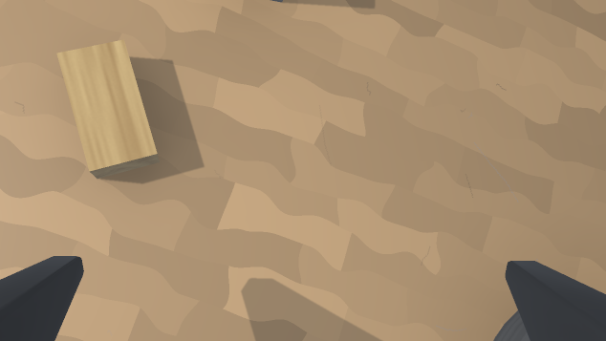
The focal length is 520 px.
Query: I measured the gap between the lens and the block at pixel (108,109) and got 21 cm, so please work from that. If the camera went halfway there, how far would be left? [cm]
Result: 10.5cm
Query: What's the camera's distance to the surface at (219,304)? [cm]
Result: 22.4cm
